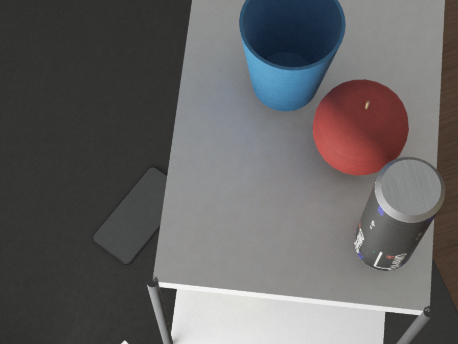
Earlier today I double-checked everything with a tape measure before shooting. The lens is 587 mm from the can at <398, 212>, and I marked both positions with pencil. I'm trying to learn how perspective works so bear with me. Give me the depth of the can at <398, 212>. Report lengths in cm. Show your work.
Distance from the camera ≈ 58.7 cm (your figure)
Answer: 58.7 cm
